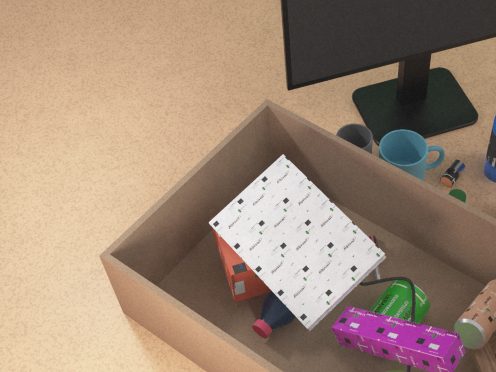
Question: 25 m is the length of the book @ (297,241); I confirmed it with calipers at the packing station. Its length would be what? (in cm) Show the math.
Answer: 25 m can't be right, so I'll go by the picture.
Distance from the camera ≈ 122.8 cm
Opposite edges: (246, 188), (348, 293)
Span in pixels = √((348 − 246)² + (293 − 188)²) = 146 px
Focal length ≈ 800 px
Physical span = distance from the camera × span in pixels / focal length = 122.8 × 146 / 800 = 22.4 cm
